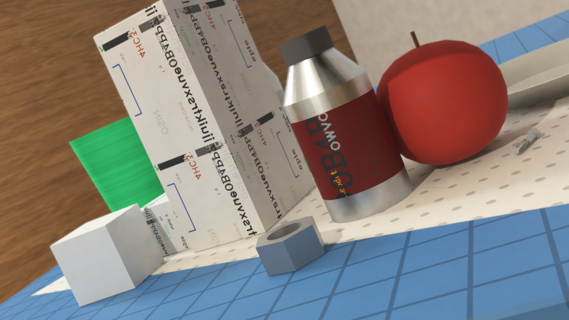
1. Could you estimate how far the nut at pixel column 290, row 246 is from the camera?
About 0.34 m from the camera.
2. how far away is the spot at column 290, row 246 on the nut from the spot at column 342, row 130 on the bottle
Roughly 0.07 m.
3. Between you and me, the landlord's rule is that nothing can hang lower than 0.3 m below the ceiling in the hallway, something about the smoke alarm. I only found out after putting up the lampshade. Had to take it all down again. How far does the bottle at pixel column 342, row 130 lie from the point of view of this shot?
Estimated at 0.37 m.
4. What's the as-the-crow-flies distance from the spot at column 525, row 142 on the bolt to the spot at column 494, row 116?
It's about 0.02 m.
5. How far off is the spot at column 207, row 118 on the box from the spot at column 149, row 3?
I get 3.52 m.
